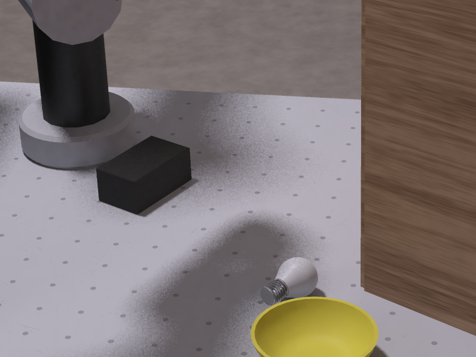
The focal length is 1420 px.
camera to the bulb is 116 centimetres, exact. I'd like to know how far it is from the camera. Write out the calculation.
Distance = 116.0 cm (as stated)
So the depth is 116.0 cm.
